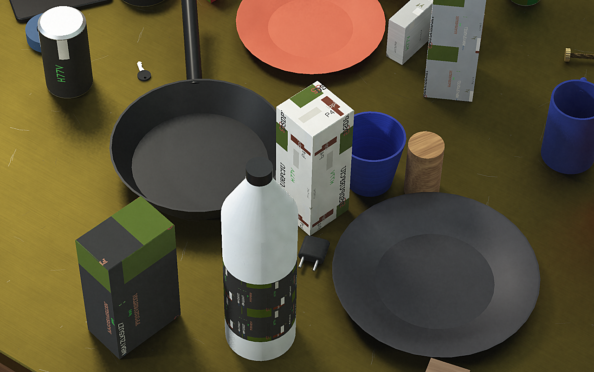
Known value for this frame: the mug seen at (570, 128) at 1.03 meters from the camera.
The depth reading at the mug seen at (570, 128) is 1.03 meters.
